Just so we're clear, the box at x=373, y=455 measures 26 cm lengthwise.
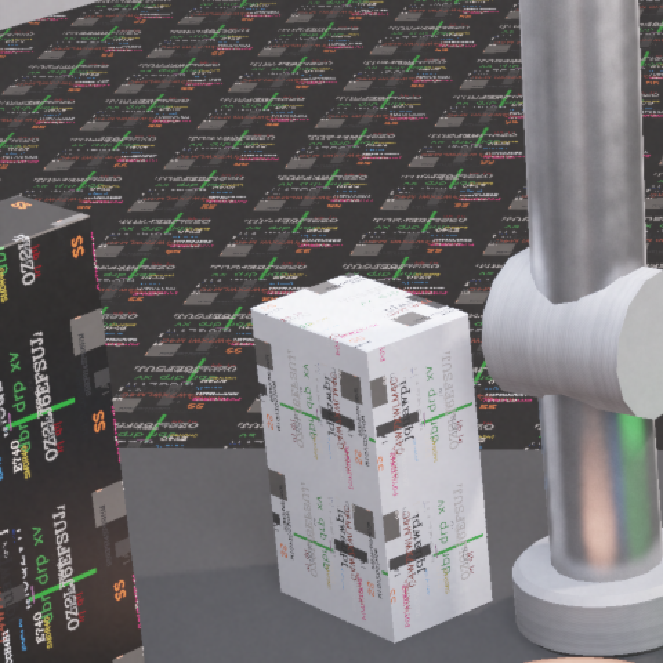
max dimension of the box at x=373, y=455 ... 26 cm
